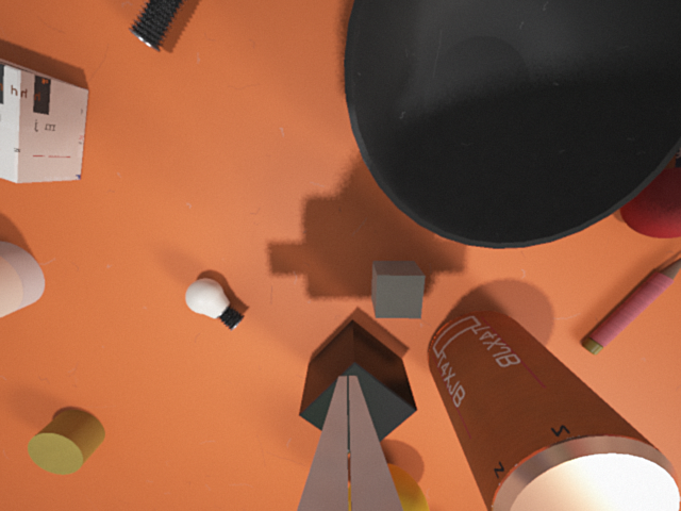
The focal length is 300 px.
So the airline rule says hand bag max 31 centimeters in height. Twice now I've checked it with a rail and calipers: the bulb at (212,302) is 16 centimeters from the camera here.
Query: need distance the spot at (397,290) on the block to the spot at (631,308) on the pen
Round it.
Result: ~14 centimeters
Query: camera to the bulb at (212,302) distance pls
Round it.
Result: 16 centimeters
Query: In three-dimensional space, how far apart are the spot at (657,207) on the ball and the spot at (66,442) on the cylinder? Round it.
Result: ~35 centimeters
